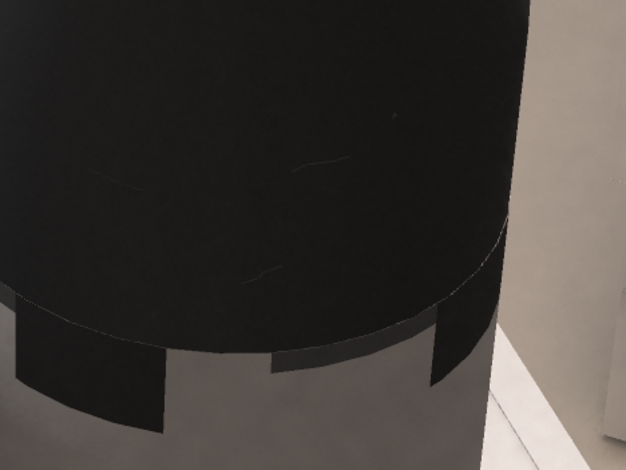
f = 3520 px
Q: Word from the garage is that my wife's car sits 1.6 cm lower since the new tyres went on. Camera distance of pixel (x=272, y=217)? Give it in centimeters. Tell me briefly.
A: It's 33.7 cm away.
